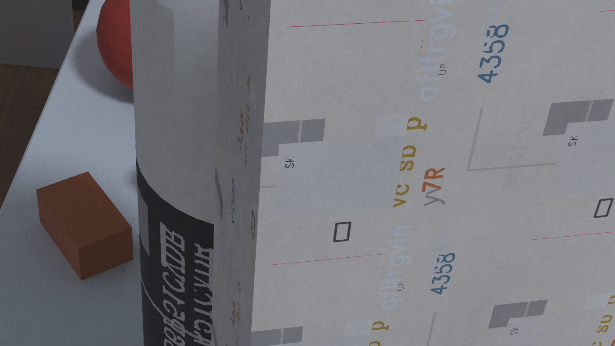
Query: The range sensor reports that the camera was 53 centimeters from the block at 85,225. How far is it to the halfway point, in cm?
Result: 26.5 centimeters
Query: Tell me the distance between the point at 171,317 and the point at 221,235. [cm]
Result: 13.5 centimeters
